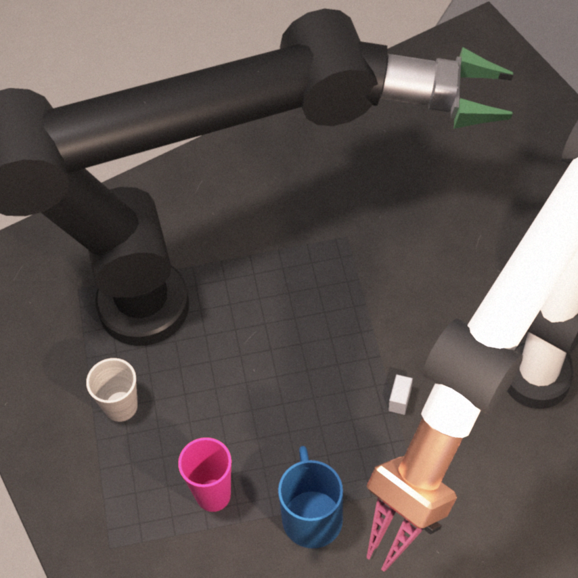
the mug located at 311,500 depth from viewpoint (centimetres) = 153
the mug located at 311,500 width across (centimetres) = 8
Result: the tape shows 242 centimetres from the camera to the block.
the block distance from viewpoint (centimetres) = 242
